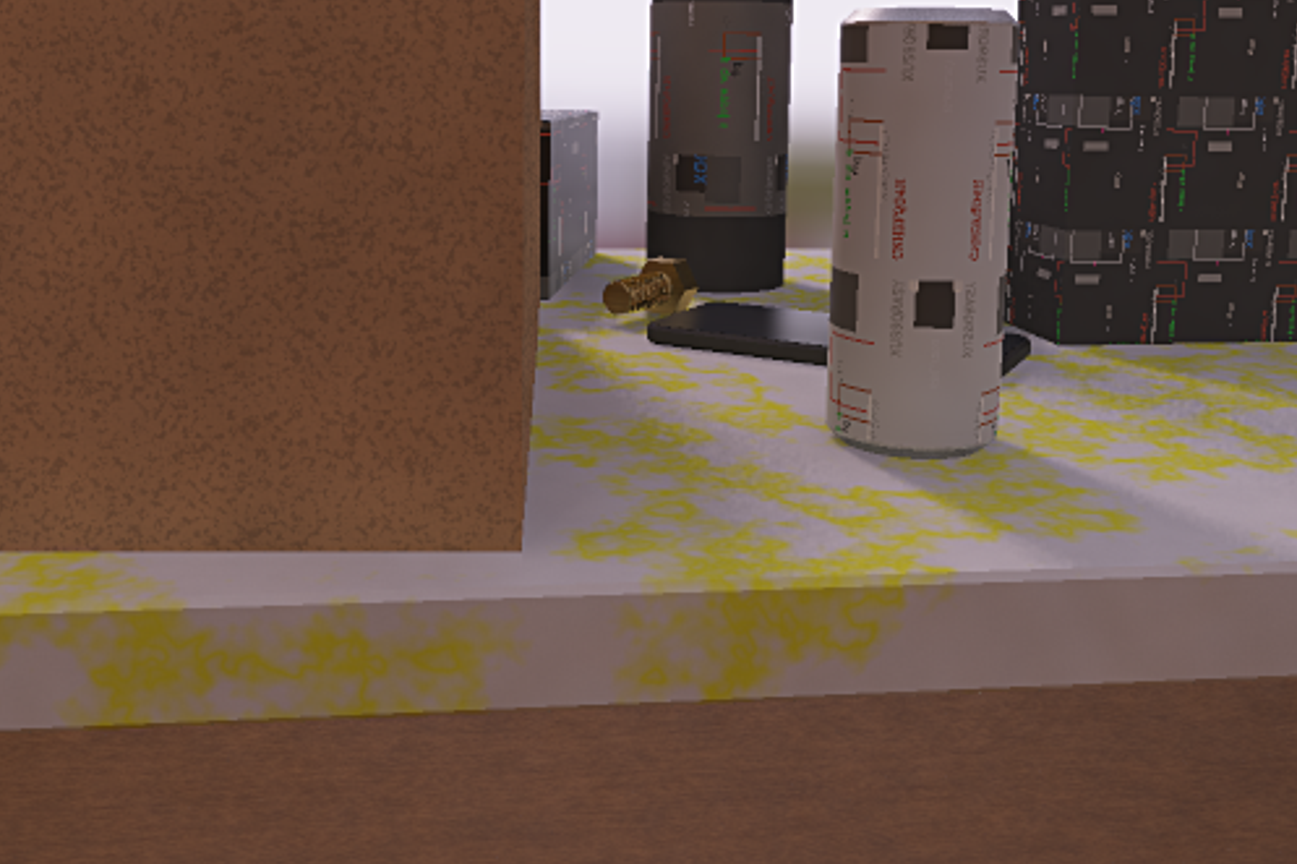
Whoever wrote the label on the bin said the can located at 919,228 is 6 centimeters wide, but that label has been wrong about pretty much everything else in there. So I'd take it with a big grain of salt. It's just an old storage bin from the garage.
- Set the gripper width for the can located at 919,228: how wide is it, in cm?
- 5.1 centimeters
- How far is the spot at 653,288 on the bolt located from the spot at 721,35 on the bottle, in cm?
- 14.5 centimeters
